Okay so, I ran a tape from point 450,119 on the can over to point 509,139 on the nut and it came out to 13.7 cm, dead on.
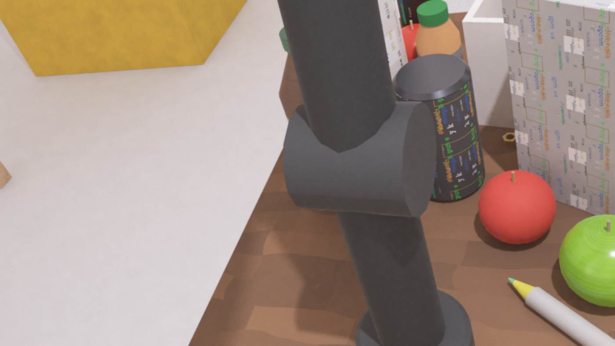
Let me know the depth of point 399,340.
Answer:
approx. 49.3 cm
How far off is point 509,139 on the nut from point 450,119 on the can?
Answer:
13.7 cm
